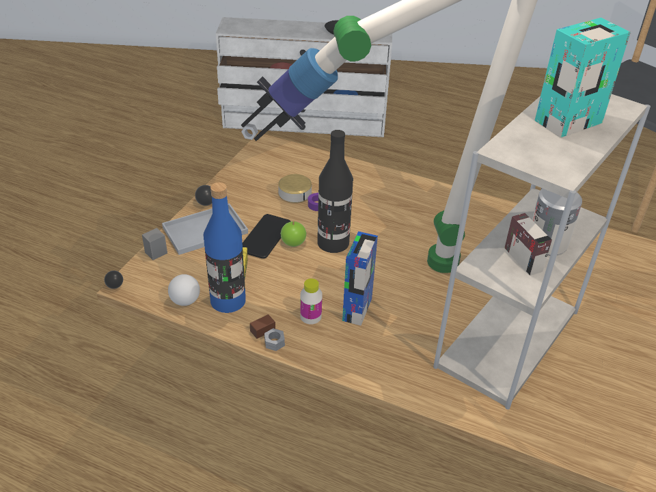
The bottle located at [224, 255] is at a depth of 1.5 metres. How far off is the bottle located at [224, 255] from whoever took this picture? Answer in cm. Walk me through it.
Depth = 150.0 cm (your figure)
So the depth is 150.0 cm.
